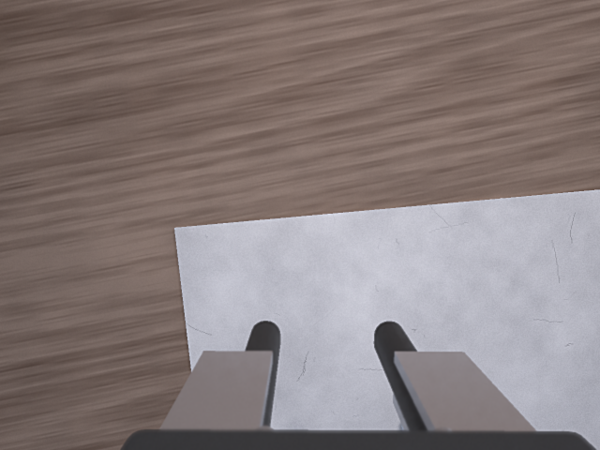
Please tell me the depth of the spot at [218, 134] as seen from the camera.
23.5 cm.
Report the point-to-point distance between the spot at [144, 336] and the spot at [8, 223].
11.2 cm or so.
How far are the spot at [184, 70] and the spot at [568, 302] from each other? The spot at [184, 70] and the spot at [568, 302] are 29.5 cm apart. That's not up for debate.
You said it's 29.5 cm.
